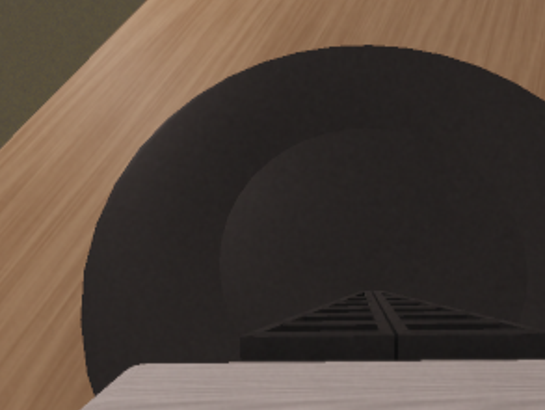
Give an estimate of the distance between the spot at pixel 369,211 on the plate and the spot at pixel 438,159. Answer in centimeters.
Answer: around 5.2 centimeters
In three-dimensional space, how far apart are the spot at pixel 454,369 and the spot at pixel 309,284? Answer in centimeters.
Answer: around 12.2 centimeters
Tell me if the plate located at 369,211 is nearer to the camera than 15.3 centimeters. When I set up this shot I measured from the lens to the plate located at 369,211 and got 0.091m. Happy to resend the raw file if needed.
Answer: yes
